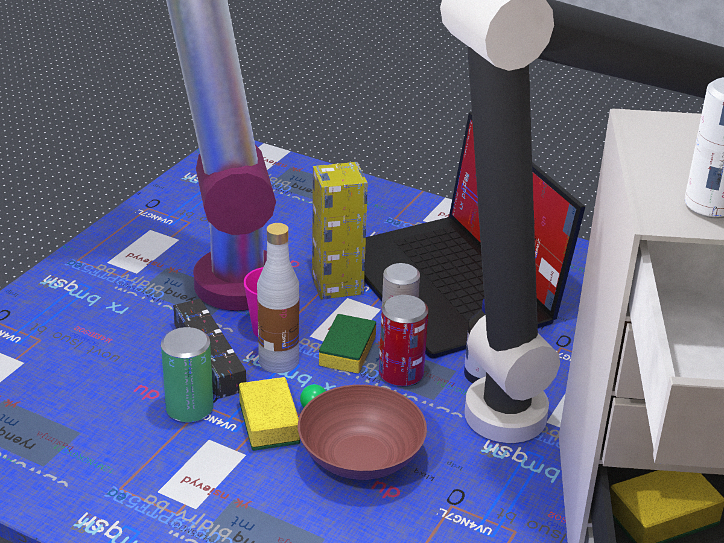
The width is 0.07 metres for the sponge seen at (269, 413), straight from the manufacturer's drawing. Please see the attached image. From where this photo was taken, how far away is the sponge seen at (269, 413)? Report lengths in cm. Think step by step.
Actual span ≈ 7.0 cm (your figure)
Edge pixels: (243, 417), (295, 409)
Span in pixels = sqrt((295 - 243)^2 + (417 - 409)^2) = 53 px
Focal length ≈ 1250 px
Depth = focal length * actual span / span in pixels = 1250 * 7.0 / 53 = 165.1 cm
